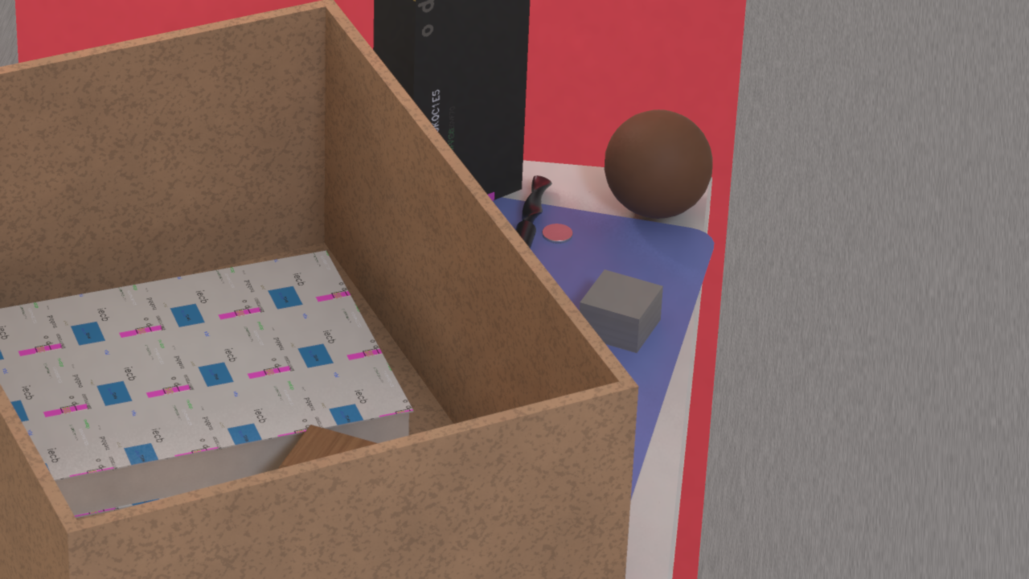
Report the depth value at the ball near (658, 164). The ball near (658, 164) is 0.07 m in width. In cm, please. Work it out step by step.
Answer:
Actual span = 7.0 cm (as stated)
Edges: (604, 164), (712, 164)
Span in pixels = 712 − 604 = 108 px
Focal length ≈ 3600 px
Depth = focal length × actual span ÷ span in pixels = 3600 × 7.0 ÷ 108 = 233.3 cm
